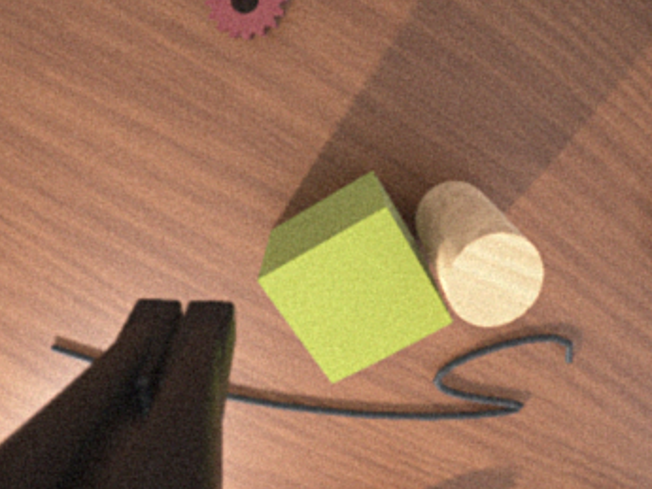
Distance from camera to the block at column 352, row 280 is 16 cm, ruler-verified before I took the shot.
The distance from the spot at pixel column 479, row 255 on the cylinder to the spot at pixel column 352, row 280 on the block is 4 cm.
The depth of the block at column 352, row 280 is 16 cm.
